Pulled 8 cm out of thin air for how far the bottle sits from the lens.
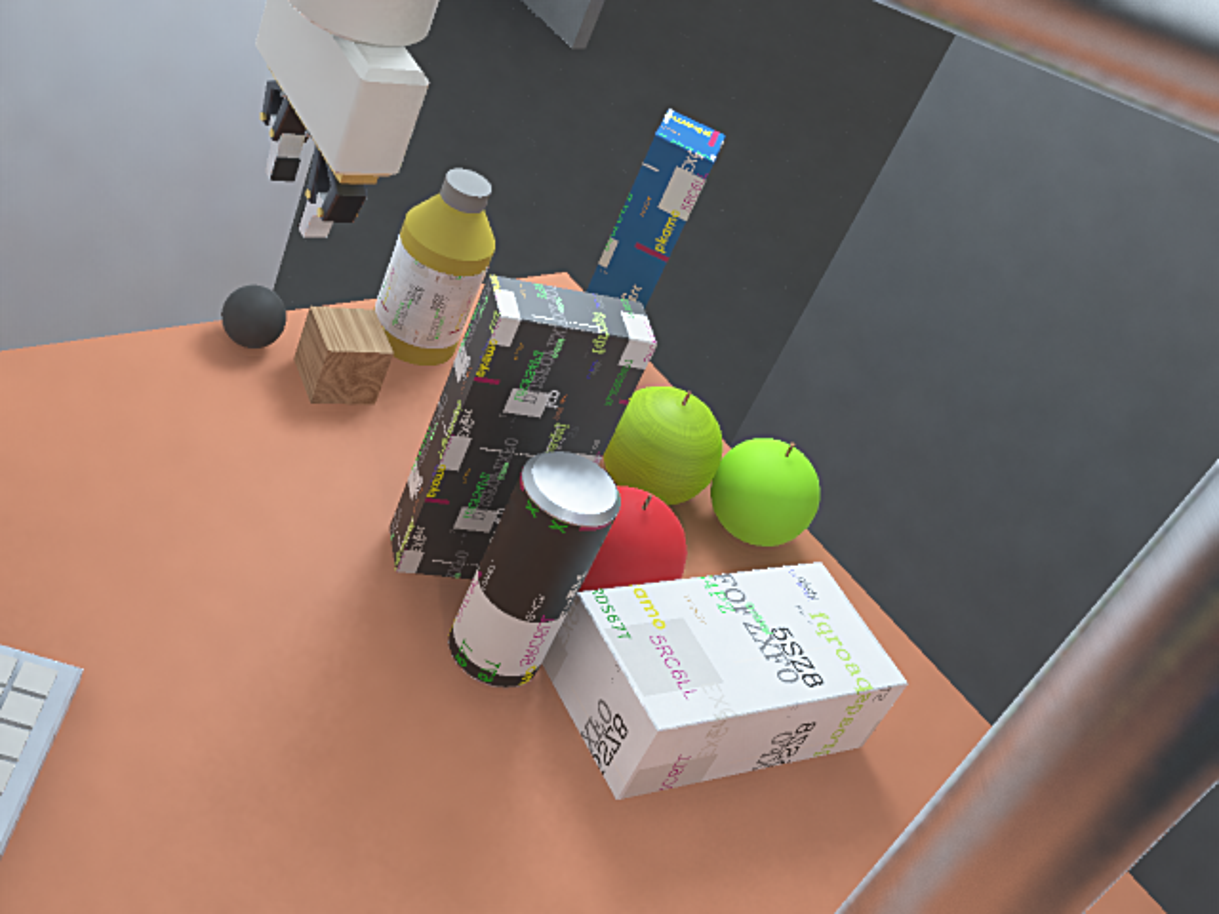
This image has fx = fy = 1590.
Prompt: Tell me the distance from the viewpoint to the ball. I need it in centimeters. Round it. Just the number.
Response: 97

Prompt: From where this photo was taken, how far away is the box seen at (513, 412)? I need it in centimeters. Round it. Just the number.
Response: 83

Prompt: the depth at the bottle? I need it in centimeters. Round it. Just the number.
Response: 100

